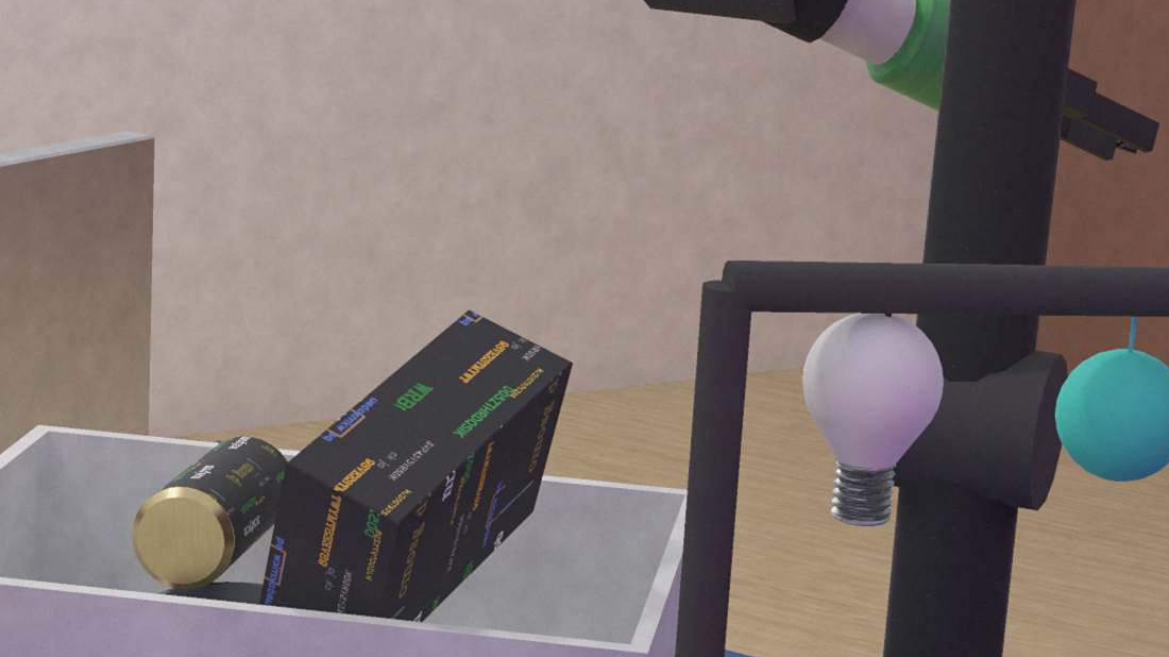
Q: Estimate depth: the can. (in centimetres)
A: Approx. 133.9 cm.
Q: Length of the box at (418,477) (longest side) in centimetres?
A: Approx. 18.9 cm.
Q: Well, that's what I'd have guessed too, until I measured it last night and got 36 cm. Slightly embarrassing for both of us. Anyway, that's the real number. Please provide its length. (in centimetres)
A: 36 cm.
